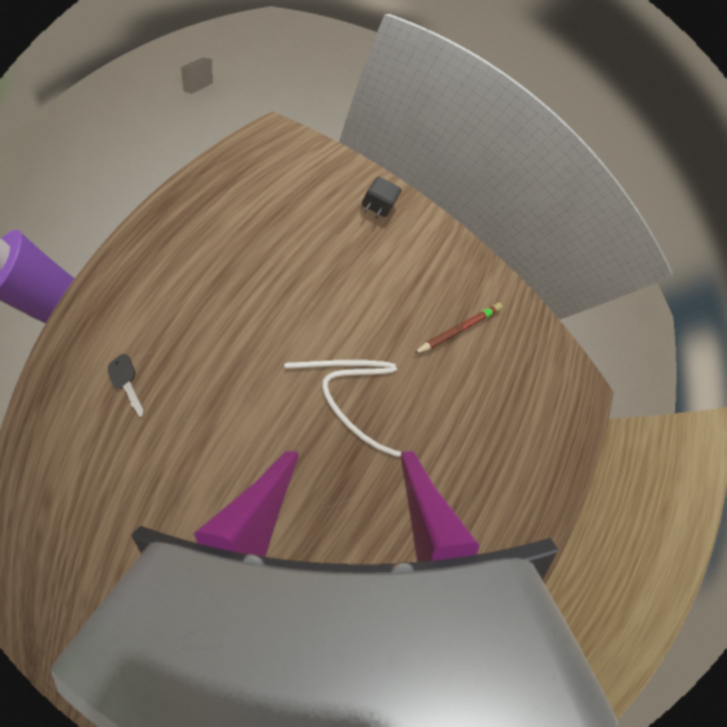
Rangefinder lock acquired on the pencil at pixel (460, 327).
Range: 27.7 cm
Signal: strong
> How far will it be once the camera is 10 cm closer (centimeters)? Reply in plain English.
That comes to 17.7 cm.
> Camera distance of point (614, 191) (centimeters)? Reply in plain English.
That's 30 cm.
